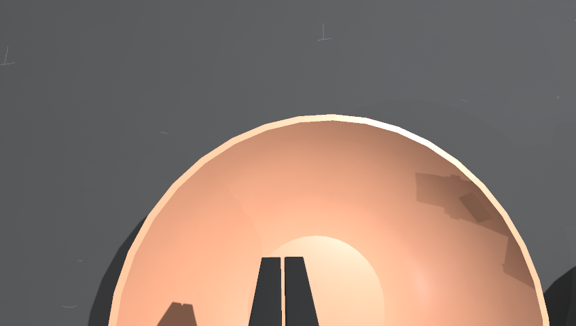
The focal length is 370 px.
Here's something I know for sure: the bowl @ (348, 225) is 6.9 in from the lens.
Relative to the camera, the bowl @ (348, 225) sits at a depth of 6.9 in.
